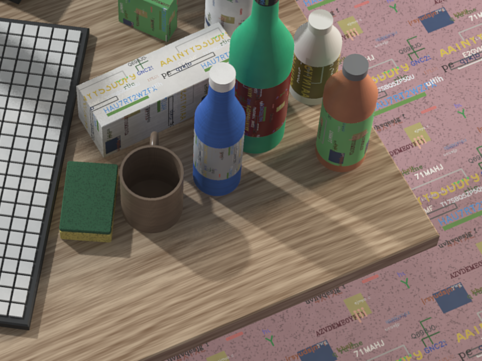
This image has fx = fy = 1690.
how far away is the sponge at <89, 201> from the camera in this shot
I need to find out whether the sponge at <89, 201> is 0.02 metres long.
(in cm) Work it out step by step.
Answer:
Actual span ≈ 10.1 cm
Endpoints: (84, 240), (93, 162)
Span in the image = √((93 − 84)² + (240 − 162)²) = 79 px
Distance = focal length × actual span / span in the image = 1690 × 10.1 / 79 = 216.1 cm
